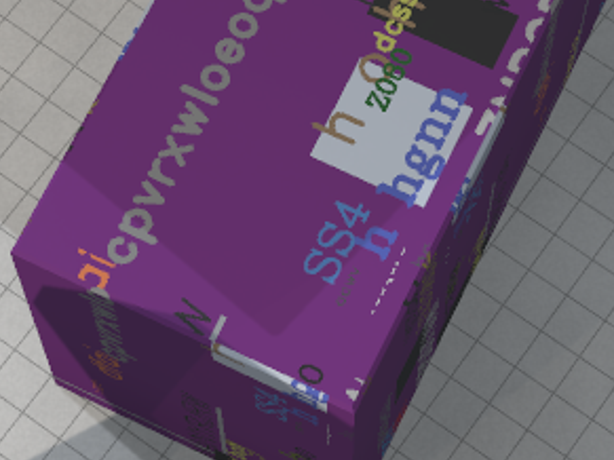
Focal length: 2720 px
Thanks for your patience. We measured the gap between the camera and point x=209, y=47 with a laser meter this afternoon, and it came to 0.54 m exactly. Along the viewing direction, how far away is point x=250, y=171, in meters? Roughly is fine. 0.53 m.
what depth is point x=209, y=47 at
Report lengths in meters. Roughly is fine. 0.54 m.
